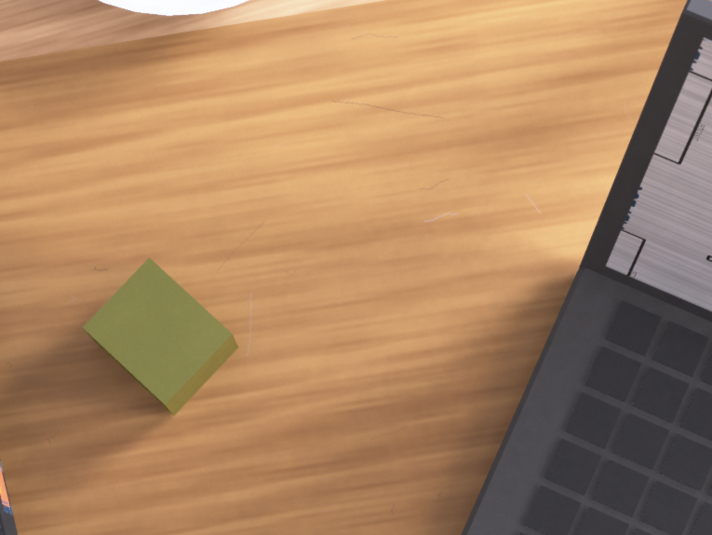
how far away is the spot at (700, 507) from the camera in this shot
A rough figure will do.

The spot at (700, 507) is at a depth of 81 cm.

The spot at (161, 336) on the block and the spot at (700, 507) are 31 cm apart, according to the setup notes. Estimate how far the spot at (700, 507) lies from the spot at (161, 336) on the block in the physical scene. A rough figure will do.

A straight line from the spot at (161, 336) on the block to the spot at (700, 507) would be 31 cm long.

